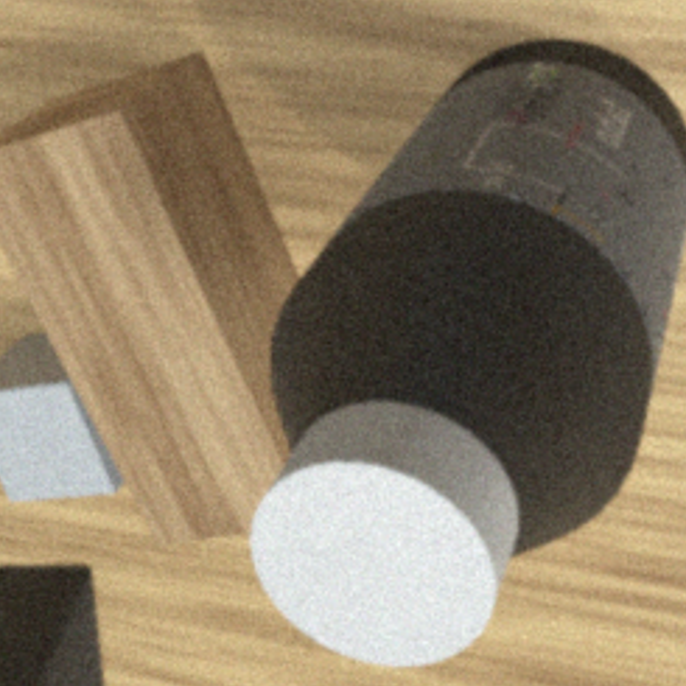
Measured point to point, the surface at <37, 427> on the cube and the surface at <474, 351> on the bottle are 15.6 centimetres apart.
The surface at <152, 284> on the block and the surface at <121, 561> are 12 centimetres apart.
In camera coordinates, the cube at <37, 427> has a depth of 28.8 centimetres.
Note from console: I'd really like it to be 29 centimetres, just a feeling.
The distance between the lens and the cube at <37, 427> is 28.8 centimetres.
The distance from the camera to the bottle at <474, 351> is 15.7 centimetres.
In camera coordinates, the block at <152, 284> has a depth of 24.8 centimetres.
